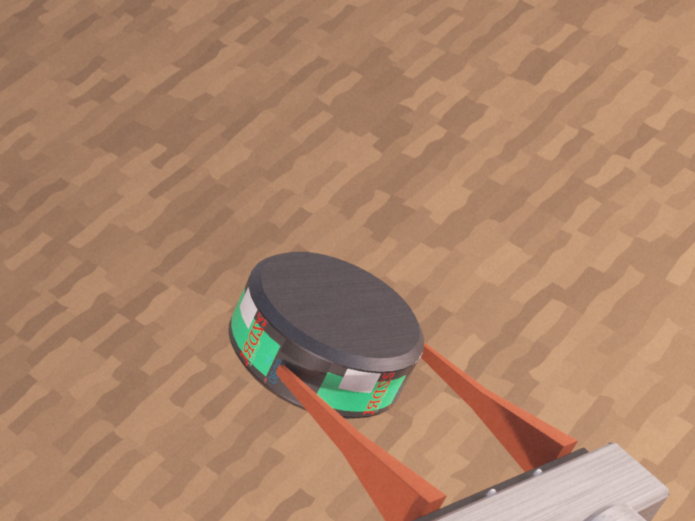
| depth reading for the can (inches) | 24.1 |
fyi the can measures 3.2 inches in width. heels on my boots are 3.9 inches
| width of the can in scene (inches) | 3.2 |
